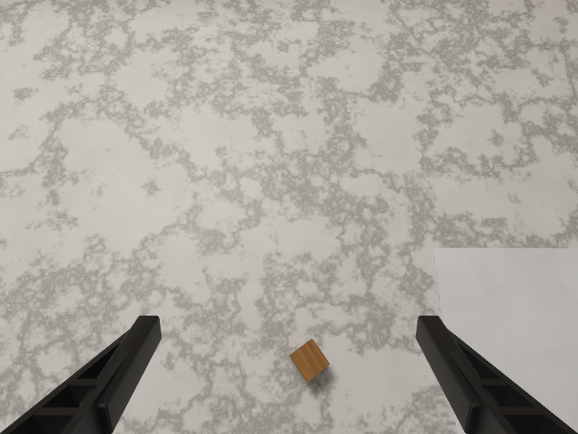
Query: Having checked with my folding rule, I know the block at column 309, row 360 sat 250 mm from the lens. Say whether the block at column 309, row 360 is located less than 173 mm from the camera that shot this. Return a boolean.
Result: false
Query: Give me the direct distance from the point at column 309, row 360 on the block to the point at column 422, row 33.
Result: 326 mm
